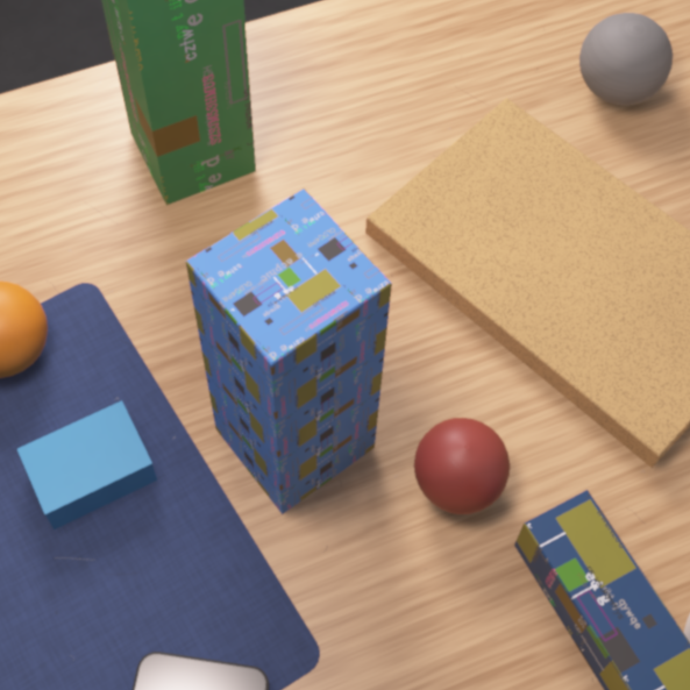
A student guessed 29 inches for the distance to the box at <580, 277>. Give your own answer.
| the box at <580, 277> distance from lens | 31.1 inches |
